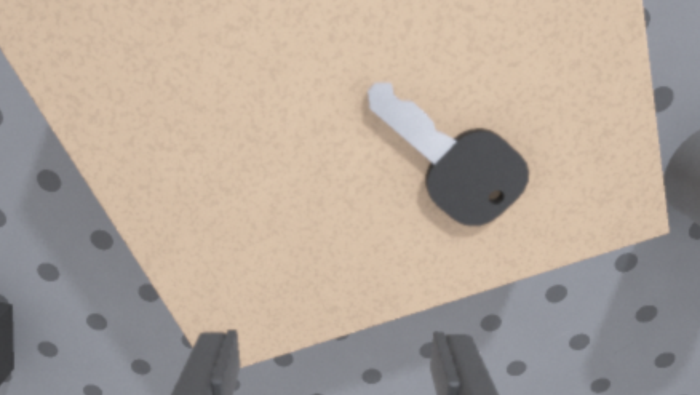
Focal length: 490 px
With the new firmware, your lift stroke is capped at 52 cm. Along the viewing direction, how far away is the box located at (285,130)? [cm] 12.1 centimetres
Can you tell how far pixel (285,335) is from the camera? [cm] 14.4 centimetres
